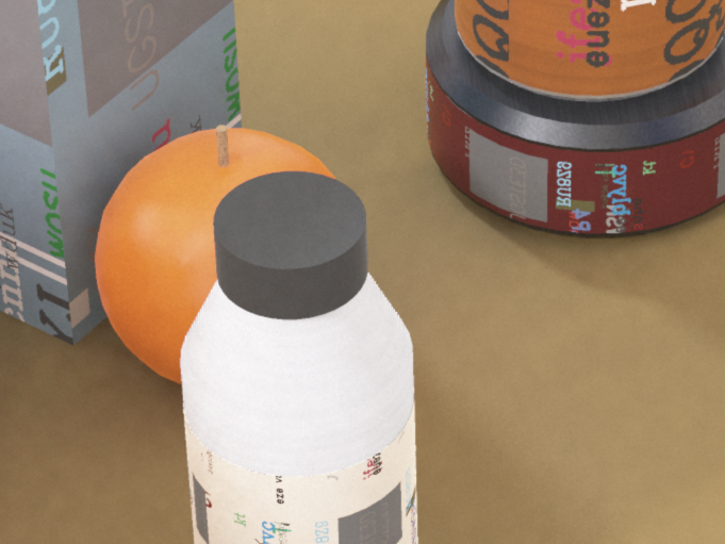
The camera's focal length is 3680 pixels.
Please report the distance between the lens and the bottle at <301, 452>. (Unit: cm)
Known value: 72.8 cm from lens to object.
Along the camera's viewing axis, the bottle at <301, 452> is 72.8 cm out.

